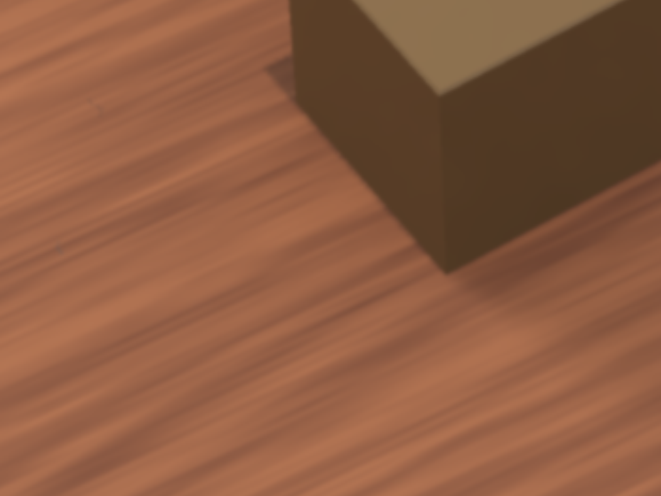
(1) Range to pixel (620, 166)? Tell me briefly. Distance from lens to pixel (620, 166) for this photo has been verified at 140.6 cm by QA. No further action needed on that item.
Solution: The camera is 140.6 cm from pixel (620, 166).
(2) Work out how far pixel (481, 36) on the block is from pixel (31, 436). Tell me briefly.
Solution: It comes to 15.6 cm.
